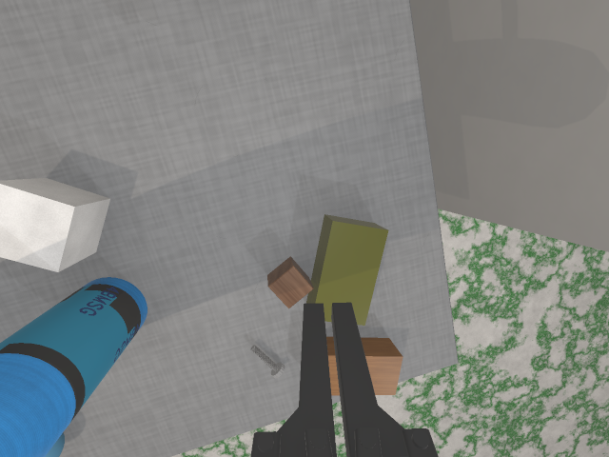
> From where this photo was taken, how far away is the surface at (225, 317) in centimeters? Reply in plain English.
About 27.6 cm from the camera.
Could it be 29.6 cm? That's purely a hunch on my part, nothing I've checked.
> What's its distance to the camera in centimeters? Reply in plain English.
I'd estimate 27.6 cm.
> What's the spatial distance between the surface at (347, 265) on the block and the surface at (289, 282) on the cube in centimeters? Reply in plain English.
About 5.1 cm, straight-line.
